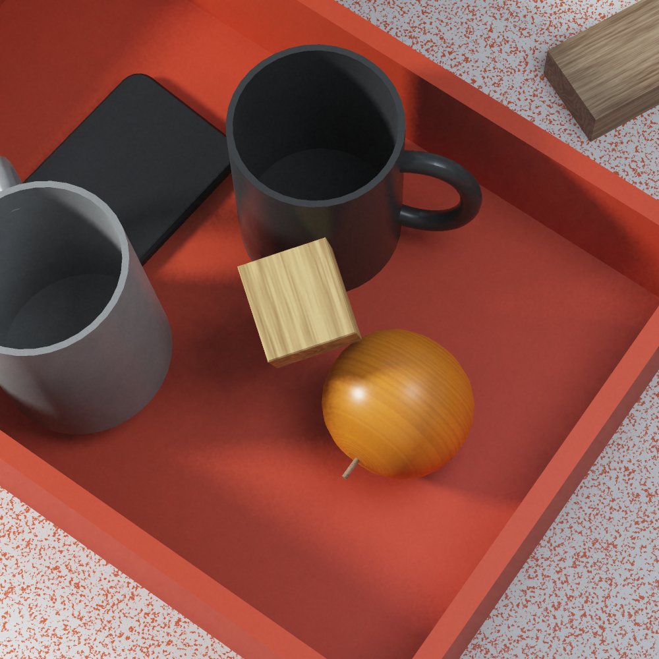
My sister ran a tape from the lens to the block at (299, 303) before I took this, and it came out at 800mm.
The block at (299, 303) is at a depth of 800mm.
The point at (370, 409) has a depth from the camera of 814mm.
